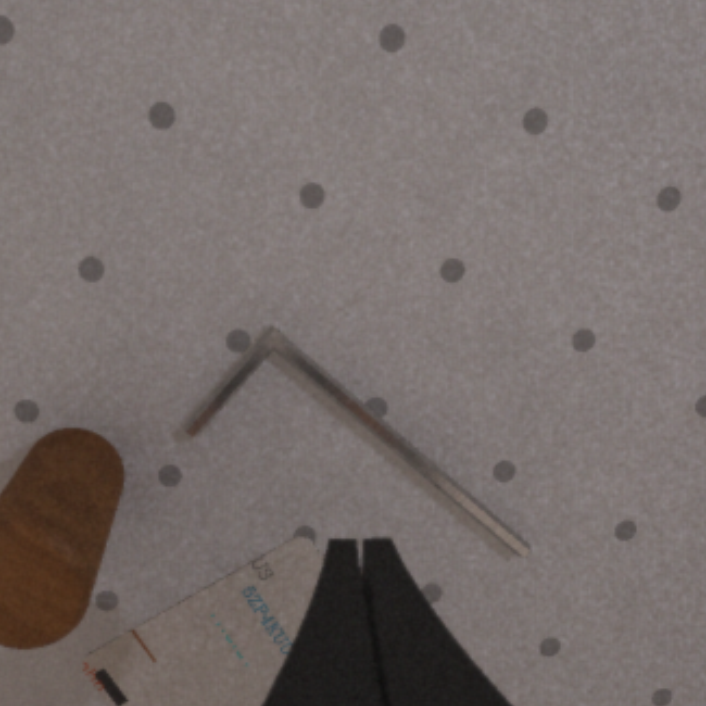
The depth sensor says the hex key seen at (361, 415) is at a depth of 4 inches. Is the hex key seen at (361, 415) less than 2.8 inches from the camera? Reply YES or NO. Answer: NO
